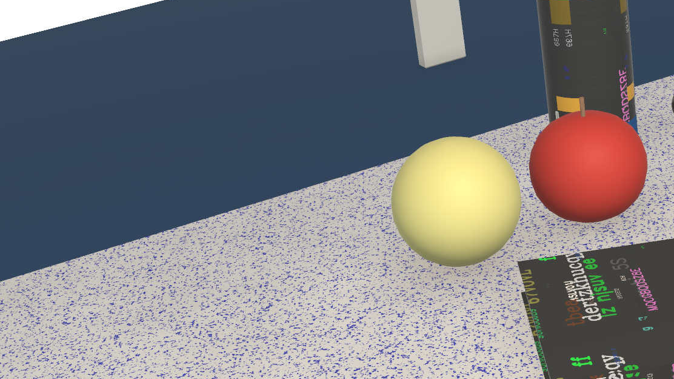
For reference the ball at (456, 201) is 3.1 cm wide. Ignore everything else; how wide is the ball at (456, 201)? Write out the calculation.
Real size: about 3.1 cm (given)
There's nothing to calculate: the width is 3.1 cm.
